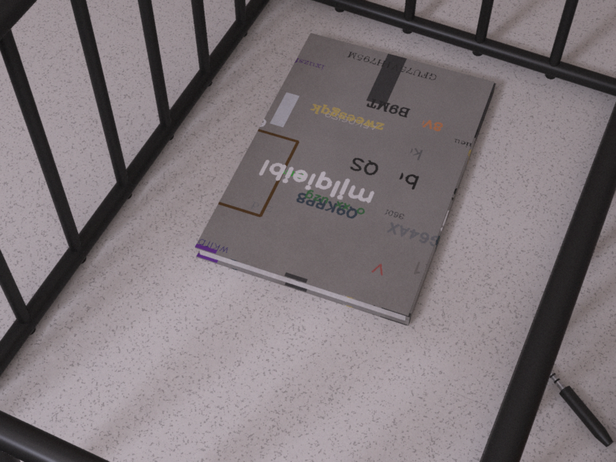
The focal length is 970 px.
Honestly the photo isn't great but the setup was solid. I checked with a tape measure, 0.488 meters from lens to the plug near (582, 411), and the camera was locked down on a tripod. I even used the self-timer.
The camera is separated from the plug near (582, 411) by 0.488 meters.
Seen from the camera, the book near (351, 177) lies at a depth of 0.569 meters.
